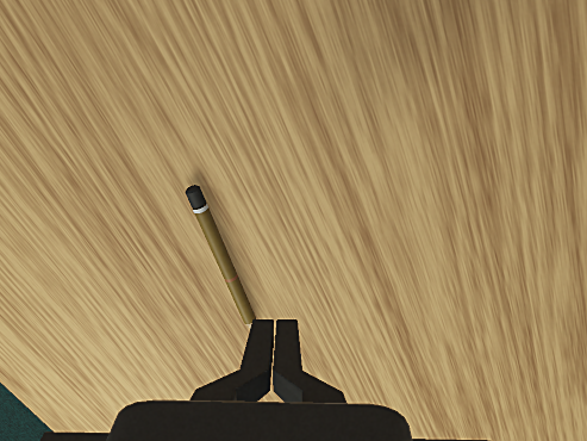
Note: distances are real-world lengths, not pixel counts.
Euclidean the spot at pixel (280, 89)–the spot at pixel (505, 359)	199 mm
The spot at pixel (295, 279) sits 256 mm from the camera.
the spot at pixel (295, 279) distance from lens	256 mm
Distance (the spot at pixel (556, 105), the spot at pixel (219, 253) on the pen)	163 mm
